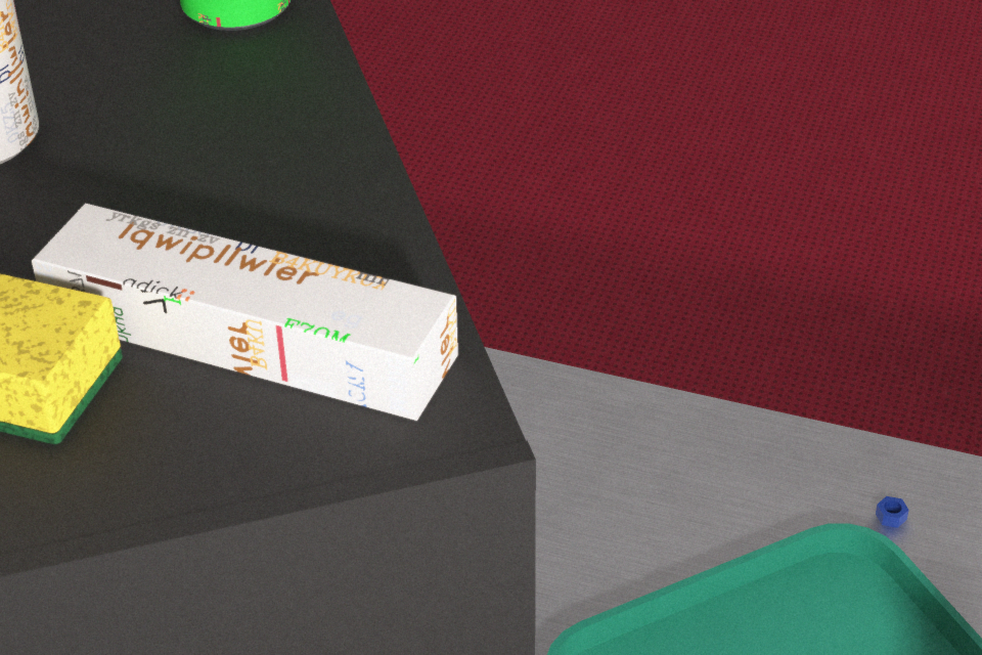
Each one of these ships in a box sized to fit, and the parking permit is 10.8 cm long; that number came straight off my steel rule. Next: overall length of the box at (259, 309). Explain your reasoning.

Distance from the camera: about 85.7 cm
Opposite edges: (35, 257), (452, 362)
Size in the image = sqrt((452 - 35)^2 + (362 - 257)^2) = 430 px
Focal length: about 1840 px
Actual size = distance from the camera * size in the image / focal length = 85.7 * 430 / 1840 = 20.0 cm
